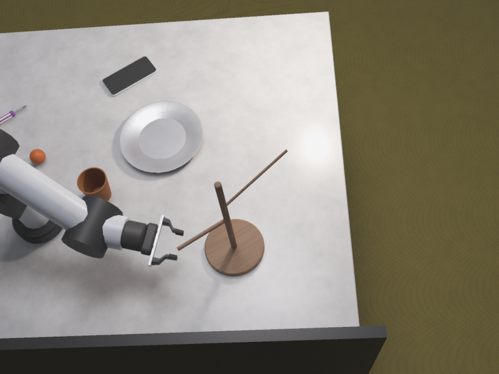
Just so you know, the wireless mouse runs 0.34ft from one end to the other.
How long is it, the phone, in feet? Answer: 0.5ft
